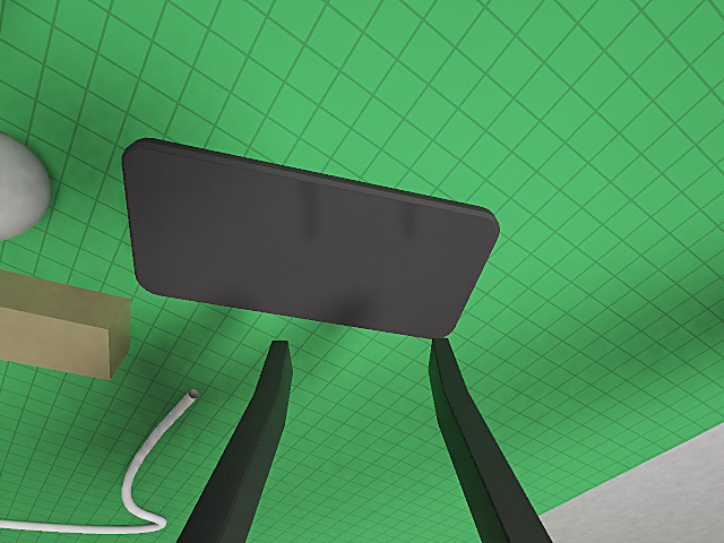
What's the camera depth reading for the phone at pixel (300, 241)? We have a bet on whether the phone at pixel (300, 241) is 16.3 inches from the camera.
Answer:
6.7 inches.
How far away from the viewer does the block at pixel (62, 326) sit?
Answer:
7 inches.
